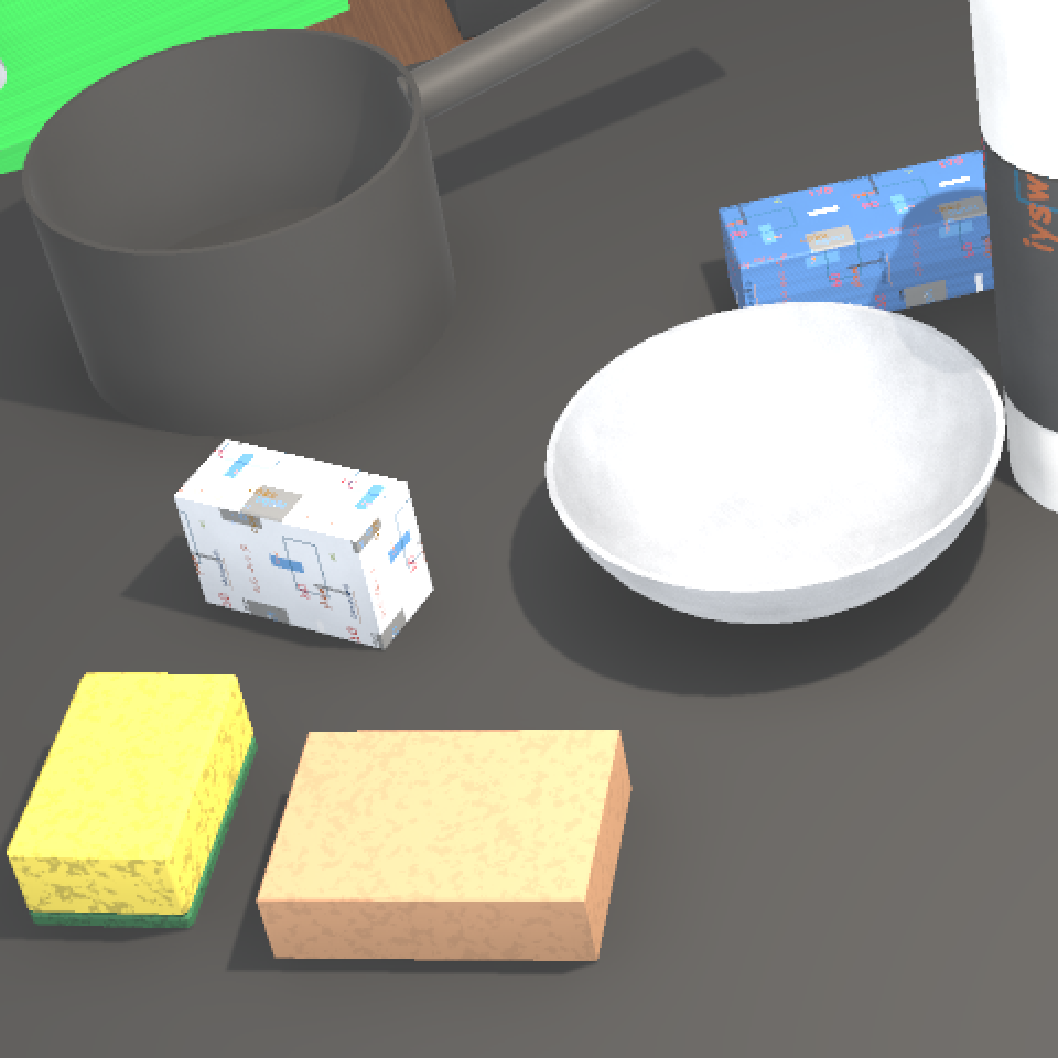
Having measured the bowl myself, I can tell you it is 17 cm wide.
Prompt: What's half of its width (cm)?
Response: 8.5 centimeters

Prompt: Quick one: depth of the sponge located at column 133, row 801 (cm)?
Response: 109.9 centimeters

